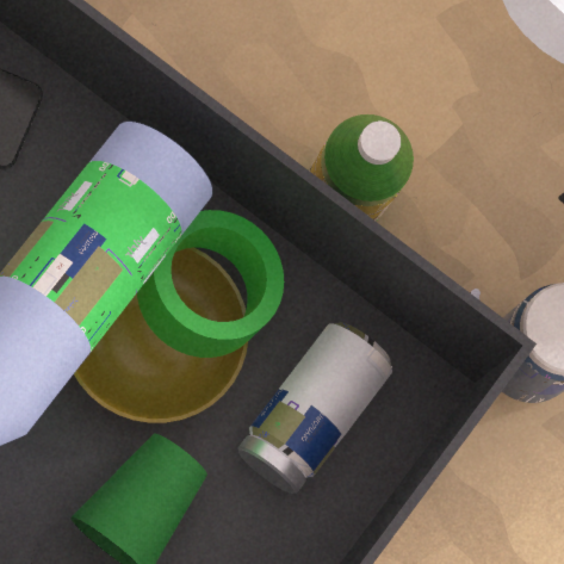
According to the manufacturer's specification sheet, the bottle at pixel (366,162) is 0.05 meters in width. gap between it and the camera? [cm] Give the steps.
True span = 5.0 cm (as stated)
Endpoints: (332, 132), (403, 186)
Span in pixels = √((403 - 332)² + (186 - 132)²) = 89 px
Focal length ≈ 2660 px
Depth = focal length · true span / span in pixels = 2660 · 5.0 / 89 = 149.4 cm
